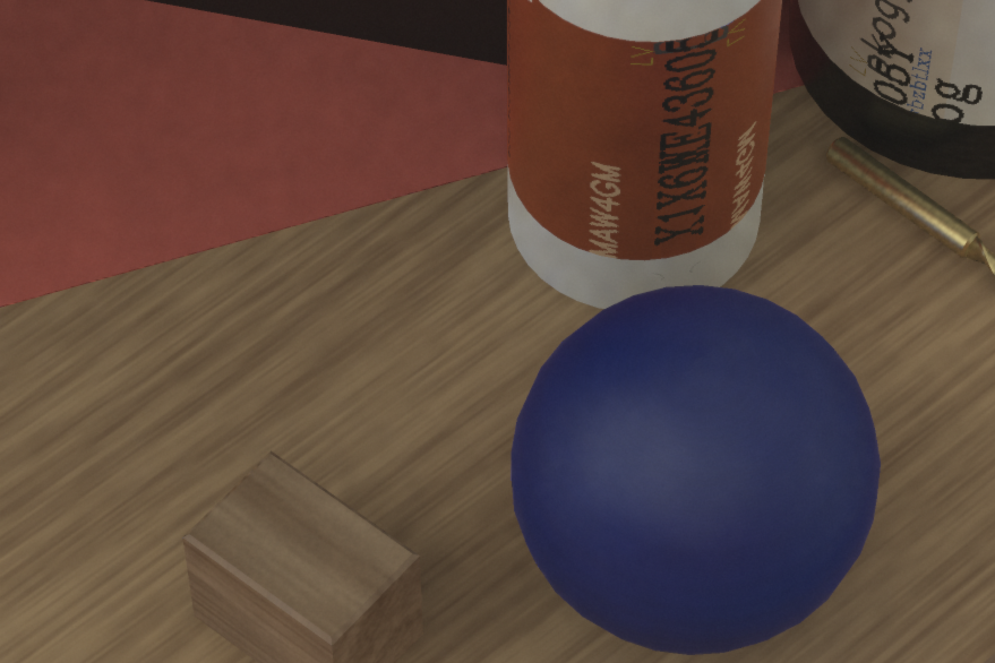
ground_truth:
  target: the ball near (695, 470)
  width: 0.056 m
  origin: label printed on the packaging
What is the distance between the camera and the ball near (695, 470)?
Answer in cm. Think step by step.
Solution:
True span: about 5.6 cm, as given
Endpoints: (511, 447), (876, 492)
Apparent span = sqrt((876 - 511)^2 + (492 - 447)^2) = 368 px
Focal length: about 3510 px
Depth = focal length * true span / apparent span = 3510 * 5.6 / 368 = 53.4 cm
